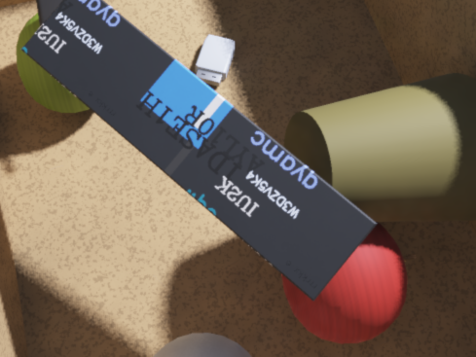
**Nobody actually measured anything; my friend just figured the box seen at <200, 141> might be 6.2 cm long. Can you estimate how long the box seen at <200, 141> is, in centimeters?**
Approximately 18.4 cm.

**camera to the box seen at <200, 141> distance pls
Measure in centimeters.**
Approximately 36.2 cm.

